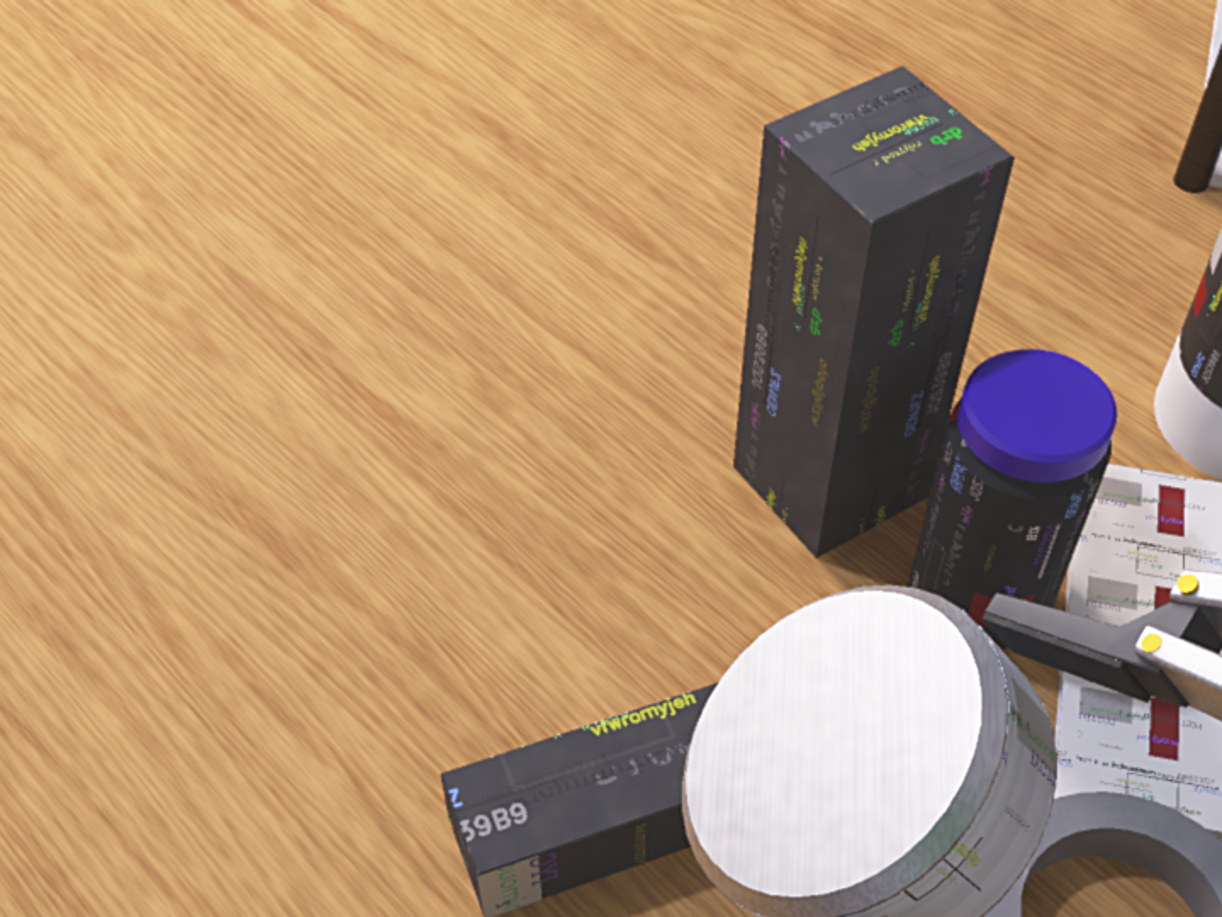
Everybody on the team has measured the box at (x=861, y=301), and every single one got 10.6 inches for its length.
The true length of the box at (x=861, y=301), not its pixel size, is 10.6 inches.
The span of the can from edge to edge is 4.2 inches.
